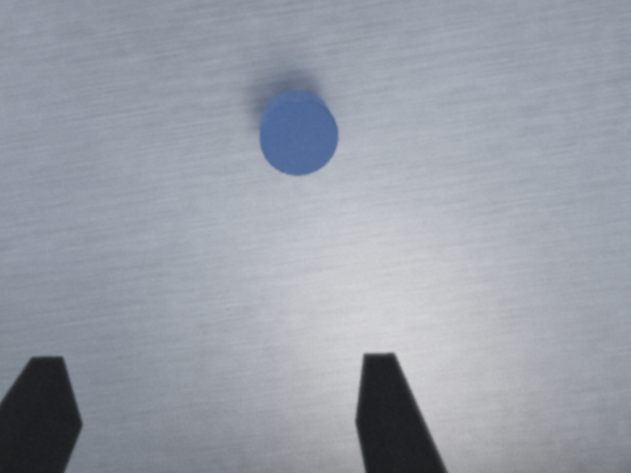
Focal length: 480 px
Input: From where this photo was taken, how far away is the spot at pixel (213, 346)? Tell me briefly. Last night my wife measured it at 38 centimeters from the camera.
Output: No need to estimate: it's 38 centimeters.
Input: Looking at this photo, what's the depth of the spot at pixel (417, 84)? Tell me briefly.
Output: The camera is 30 centimeters from the spot at pixel (417, 84).
